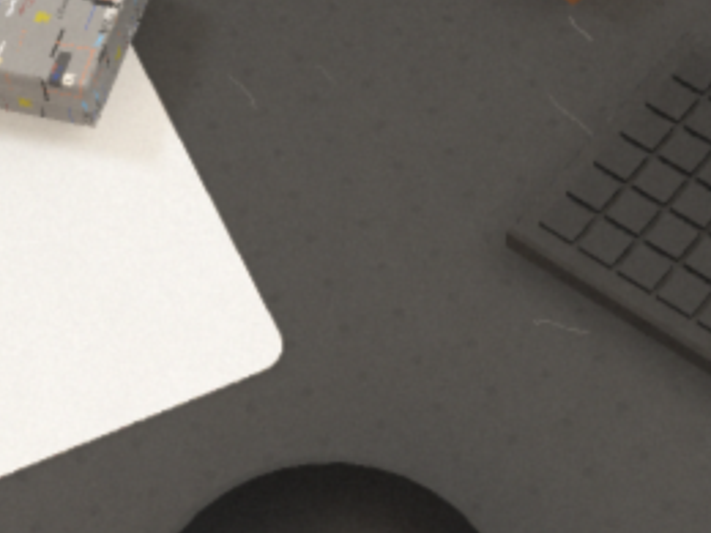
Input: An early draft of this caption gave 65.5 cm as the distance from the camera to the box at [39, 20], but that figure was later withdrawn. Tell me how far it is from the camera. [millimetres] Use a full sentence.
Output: Relative to the camera, the box at [39, 20] sits at a depth of 880 mm.
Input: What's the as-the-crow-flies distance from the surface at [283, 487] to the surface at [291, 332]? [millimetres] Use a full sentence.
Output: Going straight from the surface at [283, 487] to the surface at [291, 332] covers 96 mm.
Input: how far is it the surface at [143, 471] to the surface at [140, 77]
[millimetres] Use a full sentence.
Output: The vector from the surface at [143, 471] to the surface at [140, 77] has a length of 190 mm.
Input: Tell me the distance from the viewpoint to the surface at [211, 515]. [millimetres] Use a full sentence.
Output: The surface at [211, 515] has a depth from the camera of 738 mm.
